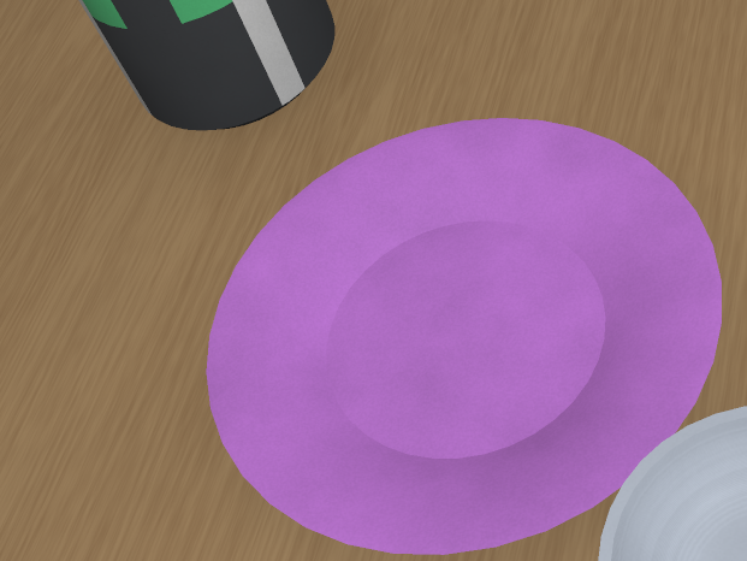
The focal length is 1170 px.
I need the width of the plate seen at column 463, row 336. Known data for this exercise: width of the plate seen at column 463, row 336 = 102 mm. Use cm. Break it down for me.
Physical size = 10.2 cm (your figure)
Answer: 10.2 cm
